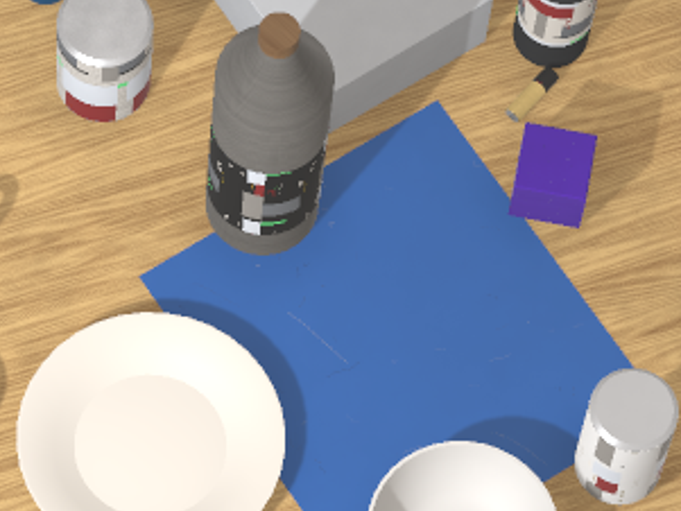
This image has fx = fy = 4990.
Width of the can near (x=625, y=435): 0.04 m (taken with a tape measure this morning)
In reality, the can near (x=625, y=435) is 0.04 m wide.
